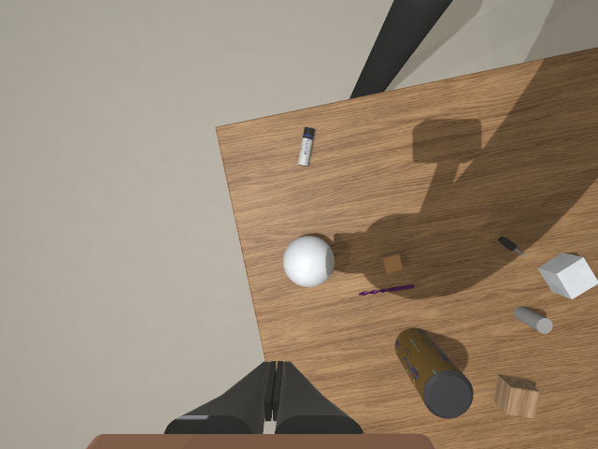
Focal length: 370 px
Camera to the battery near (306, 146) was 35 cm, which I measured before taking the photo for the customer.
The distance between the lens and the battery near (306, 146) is 35 cm.
